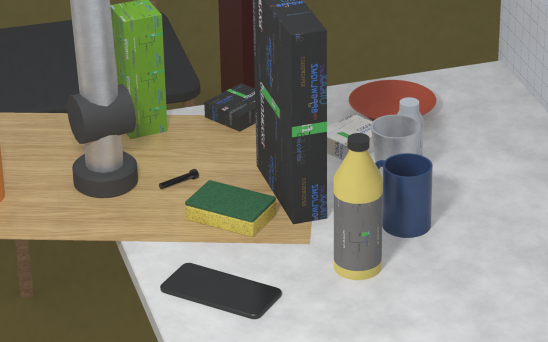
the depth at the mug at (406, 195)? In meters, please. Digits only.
2.75
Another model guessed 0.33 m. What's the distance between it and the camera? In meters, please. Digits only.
2.75
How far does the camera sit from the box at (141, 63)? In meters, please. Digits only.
3
